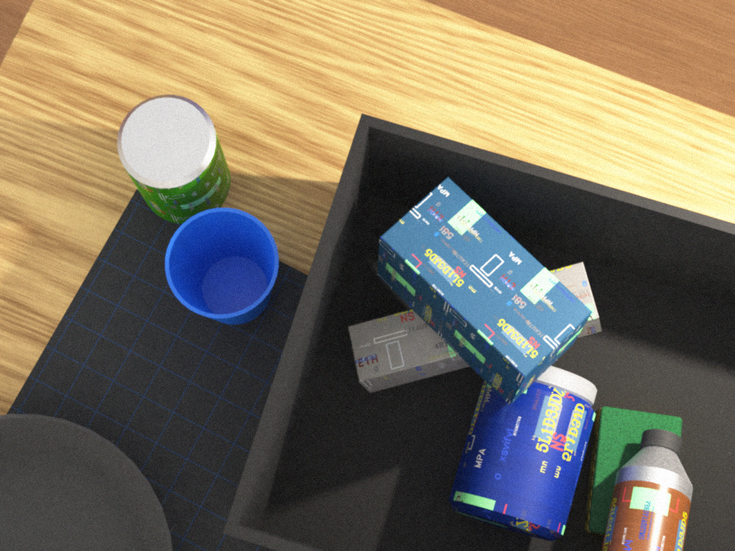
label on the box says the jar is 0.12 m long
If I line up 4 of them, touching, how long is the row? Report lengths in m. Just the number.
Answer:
0.48
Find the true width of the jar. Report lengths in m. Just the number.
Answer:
0.08
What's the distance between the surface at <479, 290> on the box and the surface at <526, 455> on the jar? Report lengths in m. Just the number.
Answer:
0.13
